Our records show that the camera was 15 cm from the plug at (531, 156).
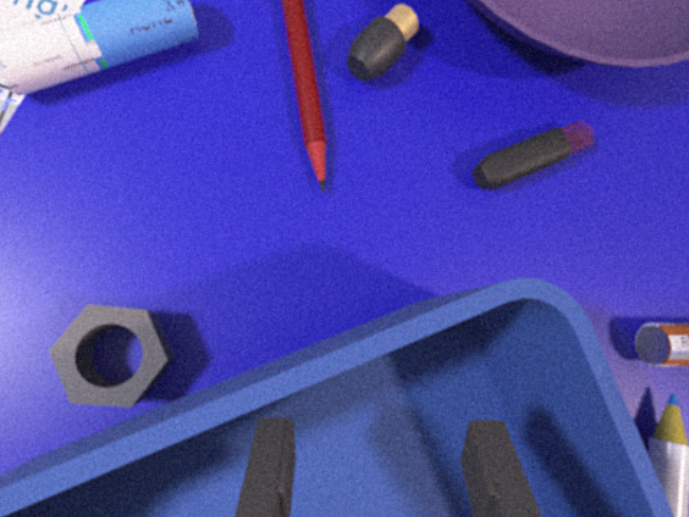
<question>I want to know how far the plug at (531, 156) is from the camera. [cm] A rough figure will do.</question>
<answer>15 cm</answer>
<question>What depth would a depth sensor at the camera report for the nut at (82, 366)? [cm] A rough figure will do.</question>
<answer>12 cm</answer>
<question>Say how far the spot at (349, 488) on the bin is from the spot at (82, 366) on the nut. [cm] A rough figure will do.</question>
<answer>8 cm</answer>
